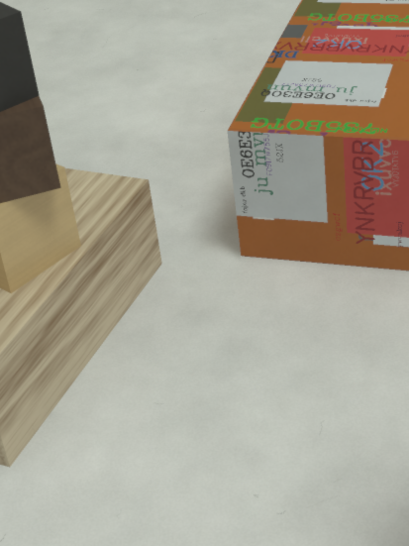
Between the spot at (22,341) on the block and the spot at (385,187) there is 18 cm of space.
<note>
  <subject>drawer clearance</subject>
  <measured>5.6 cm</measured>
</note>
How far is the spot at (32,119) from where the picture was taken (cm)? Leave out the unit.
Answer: 40.5
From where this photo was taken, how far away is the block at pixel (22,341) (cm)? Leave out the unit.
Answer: 42.2
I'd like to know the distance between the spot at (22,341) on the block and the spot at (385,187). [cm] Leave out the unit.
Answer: 18
